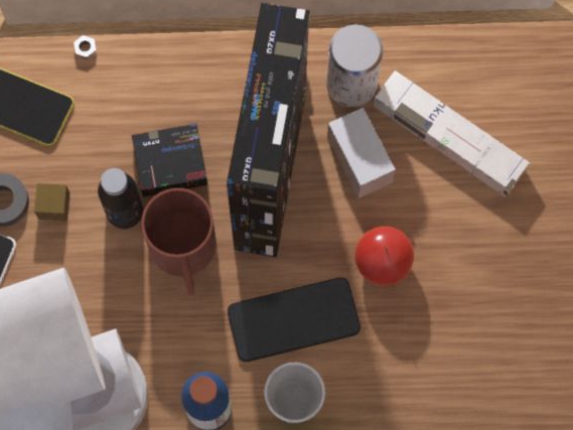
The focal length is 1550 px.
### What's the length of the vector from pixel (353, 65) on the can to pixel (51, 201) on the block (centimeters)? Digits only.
40.8

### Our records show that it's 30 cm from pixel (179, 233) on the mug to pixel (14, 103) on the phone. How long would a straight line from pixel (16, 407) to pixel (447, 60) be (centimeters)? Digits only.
113.1

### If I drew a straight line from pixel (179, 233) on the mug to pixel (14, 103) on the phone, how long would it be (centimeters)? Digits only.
30

